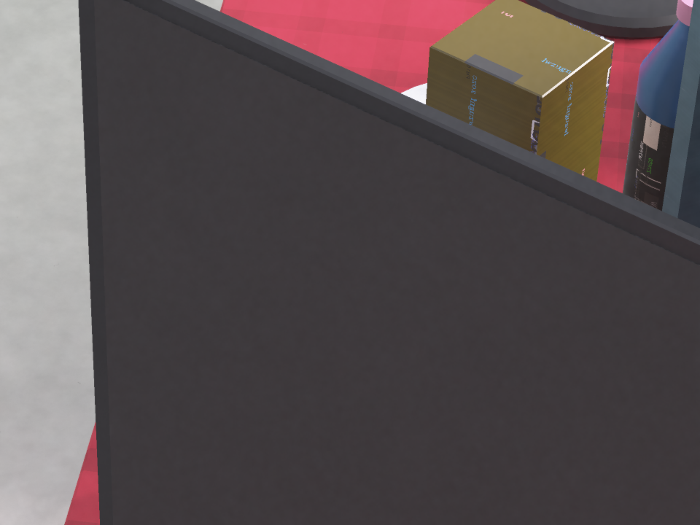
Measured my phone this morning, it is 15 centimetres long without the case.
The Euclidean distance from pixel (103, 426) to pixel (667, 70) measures 46.2 centimetres.
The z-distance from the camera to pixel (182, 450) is 106.4 centimetres.
